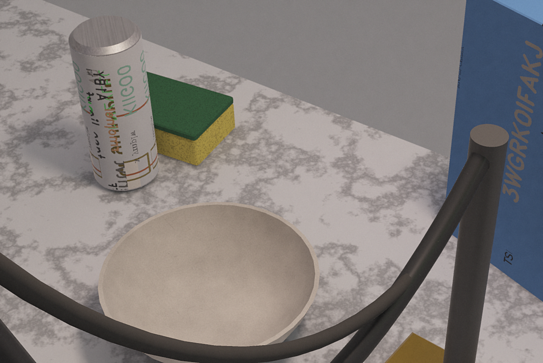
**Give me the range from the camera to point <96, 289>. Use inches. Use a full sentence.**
The depth of point <96, 289> is 27.5 inches.

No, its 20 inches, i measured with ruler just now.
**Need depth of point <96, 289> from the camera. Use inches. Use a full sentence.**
The camera sees point <96, 289> at a depth of 20 inches.

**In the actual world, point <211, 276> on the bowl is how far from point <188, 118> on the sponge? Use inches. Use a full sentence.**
Measured in 3D, the distance from point <211, 276> on the bowl to point <188, 118> on the sponge is 4.6 inches.

